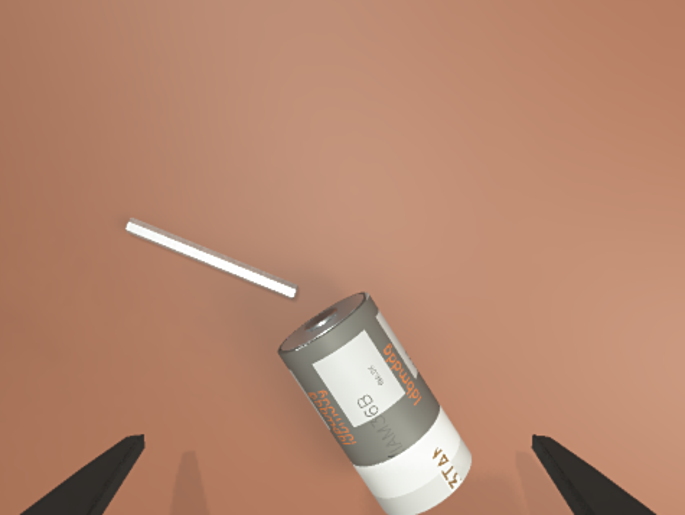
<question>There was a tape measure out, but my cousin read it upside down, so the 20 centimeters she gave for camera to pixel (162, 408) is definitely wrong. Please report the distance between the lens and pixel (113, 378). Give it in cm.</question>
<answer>20.4</answer>
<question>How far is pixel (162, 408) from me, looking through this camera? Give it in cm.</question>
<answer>20.5</answer>
